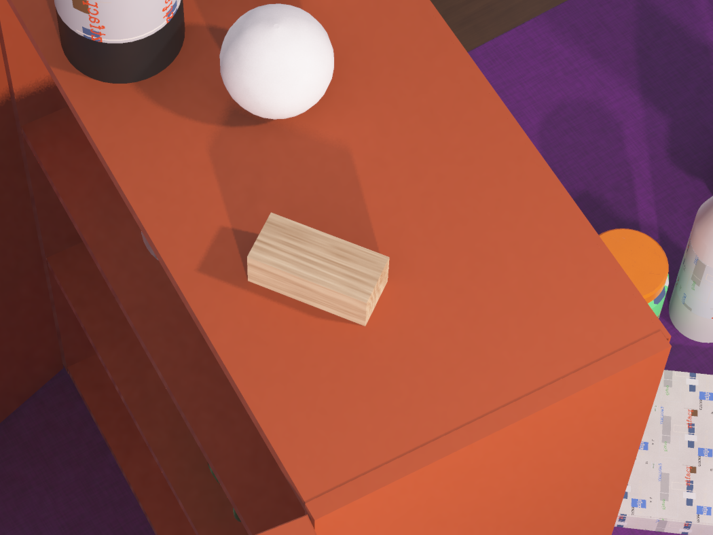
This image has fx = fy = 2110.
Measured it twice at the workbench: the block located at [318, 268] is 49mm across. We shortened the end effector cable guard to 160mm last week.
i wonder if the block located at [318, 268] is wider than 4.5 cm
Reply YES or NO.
YES
